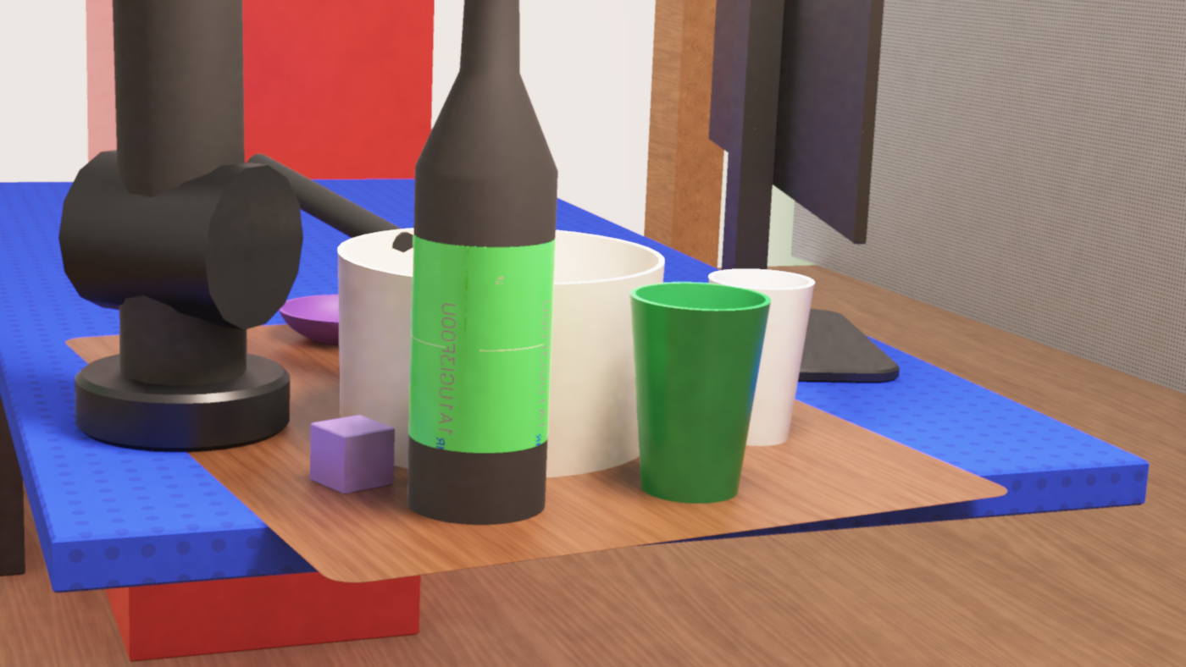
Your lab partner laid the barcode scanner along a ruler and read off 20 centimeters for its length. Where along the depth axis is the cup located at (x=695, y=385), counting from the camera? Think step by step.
Actual size ≈ 13.1 cm
Edge pixels: (700, 283), (700, 503)
Apparent size = 503 − 283 = 220 px
Focal length ≈ 1890 px
Depth = focal length × actual size / apparent size = 1890 × 13.1 / 220 = 112.5 cm
